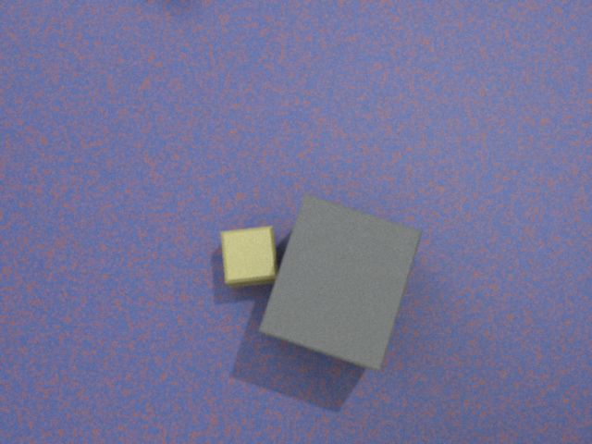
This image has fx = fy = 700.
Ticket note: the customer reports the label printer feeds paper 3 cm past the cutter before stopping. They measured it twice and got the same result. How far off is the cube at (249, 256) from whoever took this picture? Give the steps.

Actual size ≈ 2.4 cm
Endpoints: (224, 259), (276, 254)
Size in the image = √((276 − 224)² + (259 − 254)²) = 52 px
Distance from the camera = focal length × actual size / size in the image = 700 × 2.4 / 52 = 32.3 cm
